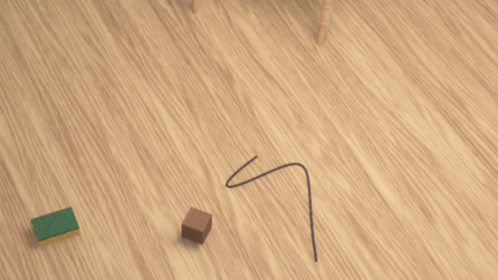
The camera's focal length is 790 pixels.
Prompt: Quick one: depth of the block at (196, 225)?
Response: 185 centimetres

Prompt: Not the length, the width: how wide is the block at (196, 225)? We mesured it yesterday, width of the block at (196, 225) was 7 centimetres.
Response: 7 centimetres

